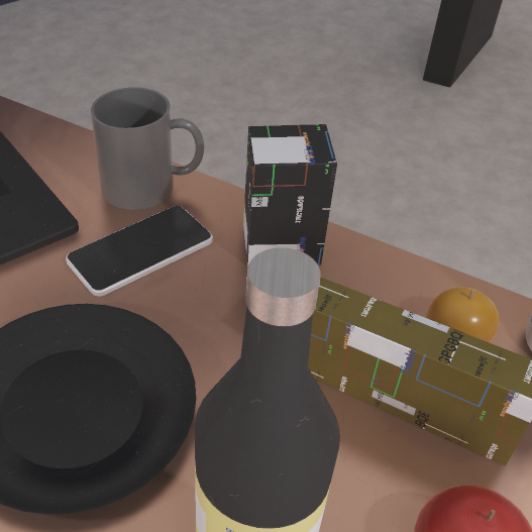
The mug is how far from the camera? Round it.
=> 75 centimetres
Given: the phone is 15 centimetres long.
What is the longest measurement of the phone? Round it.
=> 15 centimetres
